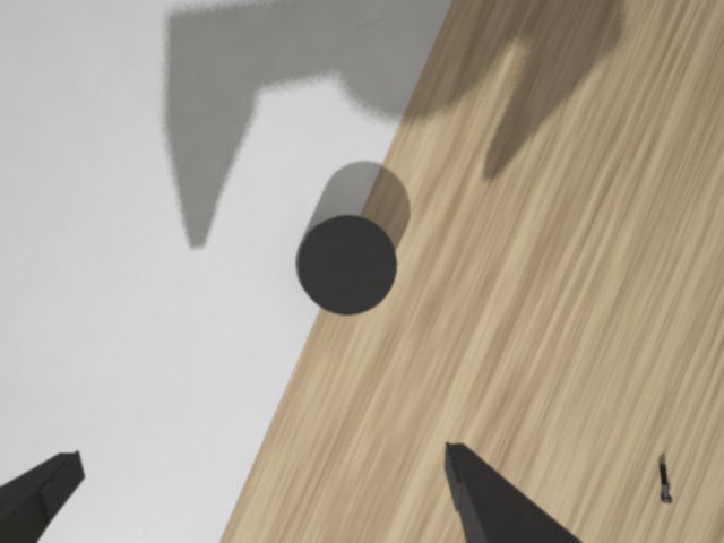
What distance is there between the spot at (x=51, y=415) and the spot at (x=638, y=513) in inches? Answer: 10 in
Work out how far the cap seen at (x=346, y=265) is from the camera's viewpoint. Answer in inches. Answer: 6.2 in
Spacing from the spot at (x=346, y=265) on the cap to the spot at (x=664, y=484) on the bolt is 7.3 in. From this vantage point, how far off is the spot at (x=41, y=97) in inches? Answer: 5.9 in
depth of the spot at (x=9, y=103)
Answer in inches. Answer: 5.8 in
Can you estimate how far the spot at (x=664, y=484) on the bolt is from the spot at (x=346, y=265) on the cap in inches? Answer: 7.3 in
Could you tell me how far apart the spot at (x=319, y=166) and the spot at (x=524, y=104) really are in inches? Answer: 3.6 in
